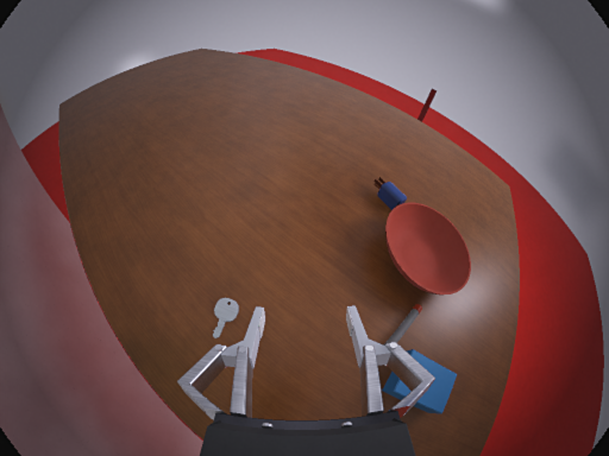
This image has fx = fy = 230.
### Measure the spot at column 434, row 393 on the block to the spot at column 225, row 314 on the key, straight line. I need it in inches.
9.9 inches

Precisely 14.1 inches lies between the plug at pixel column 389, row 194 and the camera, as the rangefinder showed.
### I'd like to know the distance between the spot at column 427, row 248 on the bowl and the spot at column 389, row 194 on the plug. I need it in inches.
4.4 inches

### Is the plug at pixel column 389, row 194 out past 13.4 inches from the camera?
yep

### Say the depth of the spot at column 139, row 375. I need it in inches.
24.7 inches

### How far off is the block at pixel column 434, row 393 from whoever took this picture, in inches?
6.9 inches

